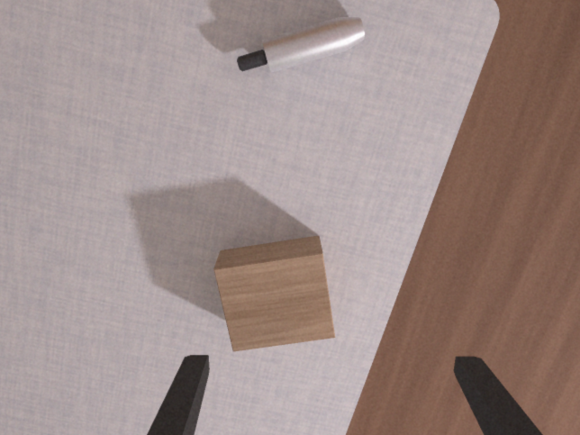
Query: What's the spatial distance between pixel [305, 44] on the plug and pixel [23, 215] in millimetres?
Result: 138 mm
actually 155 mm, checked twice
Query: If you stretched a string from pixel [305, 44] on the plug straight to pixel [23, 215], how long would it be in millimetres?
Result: 155 mm
